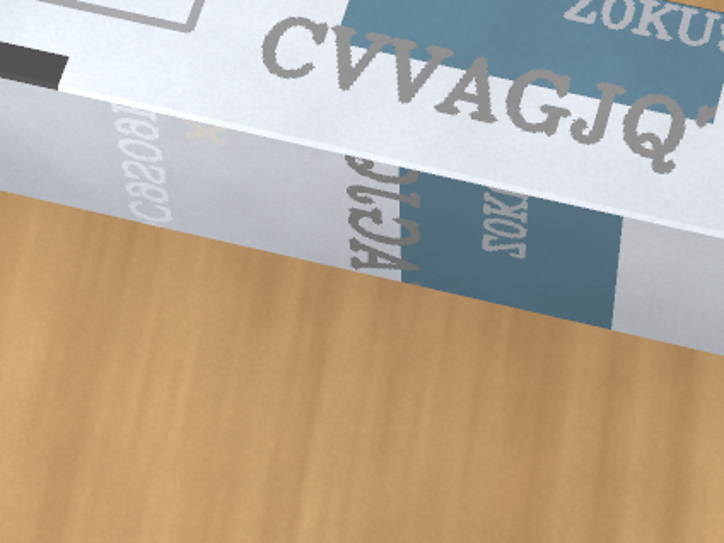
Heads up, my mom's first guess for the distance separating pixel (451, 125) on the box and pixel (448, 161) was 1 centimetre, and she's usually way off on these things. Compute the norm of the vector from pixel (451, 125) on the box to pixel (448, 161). 0.7 centimetres
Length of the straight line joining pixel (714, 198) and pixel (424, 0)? 6.6 centimetres
